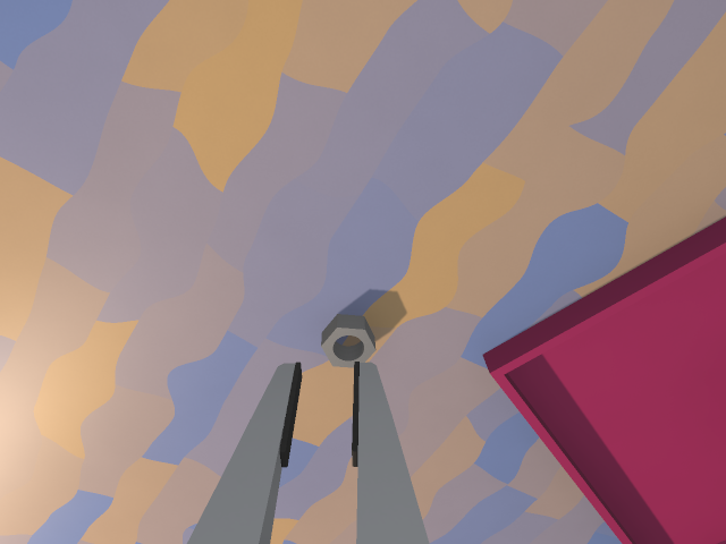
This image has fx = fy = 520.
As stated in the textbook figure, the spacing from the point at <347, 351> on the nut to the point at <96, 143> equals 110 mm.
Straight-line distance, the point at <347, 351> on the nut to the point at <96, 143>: 110 mm.
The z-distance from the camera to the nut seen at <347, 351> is 197 mm.
